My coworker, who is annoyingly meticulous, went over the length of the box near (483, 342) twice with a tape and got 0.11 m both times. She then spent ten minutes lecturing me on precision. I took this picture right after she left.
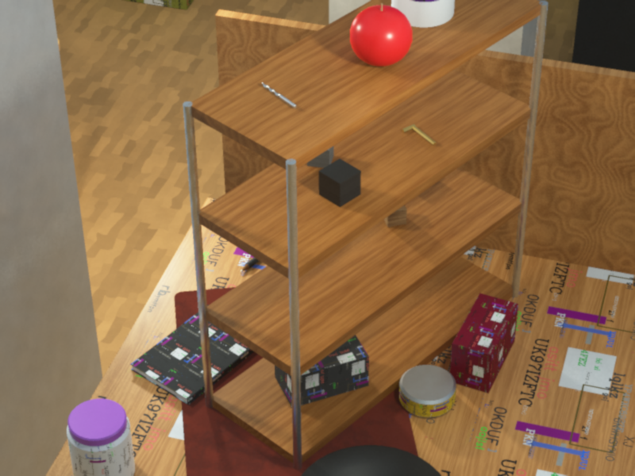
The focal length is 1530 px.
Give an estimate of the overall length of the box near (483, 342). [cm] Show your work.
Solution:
True span = 11.0 cm (your figure)
So the length is 11.0 cm.
